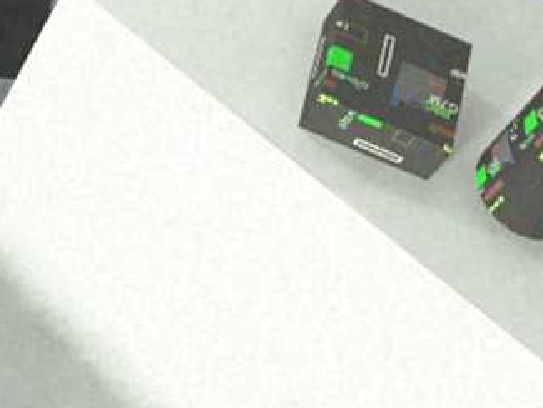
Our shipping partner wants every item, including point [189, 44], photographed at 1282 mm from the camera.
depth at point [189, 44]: 1172 mm
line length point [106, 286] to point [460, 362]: 241 mm
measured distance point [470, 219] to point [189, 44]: 177 mm
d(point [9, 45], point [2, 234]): 275 mm
